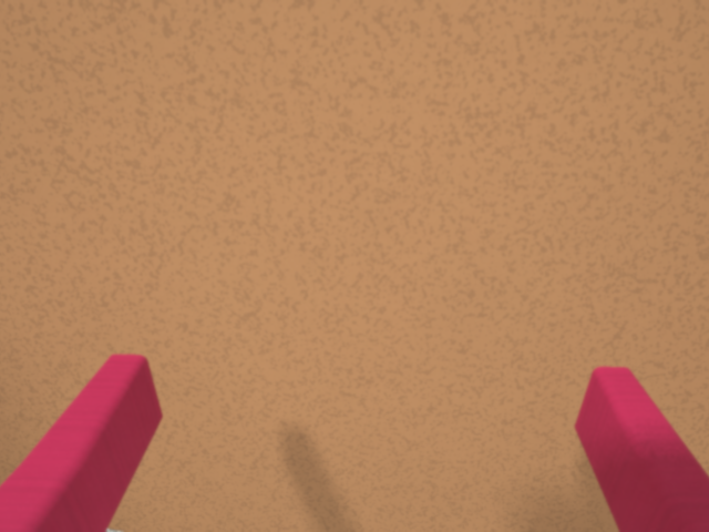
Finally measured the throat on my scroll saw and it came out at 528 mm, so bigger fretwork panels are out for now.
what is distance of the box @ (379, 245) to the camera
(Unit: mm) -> Approximately 113 mm.
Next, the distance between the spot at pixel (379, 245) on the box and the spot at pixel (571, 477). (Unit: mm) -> About 94 mm.
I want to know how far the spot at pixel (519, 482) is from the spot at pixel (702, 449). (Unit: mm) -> I'd say 51 mm.
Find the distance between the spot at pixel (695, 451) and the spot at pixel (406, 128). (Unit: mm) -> My estimate is 122 mm.
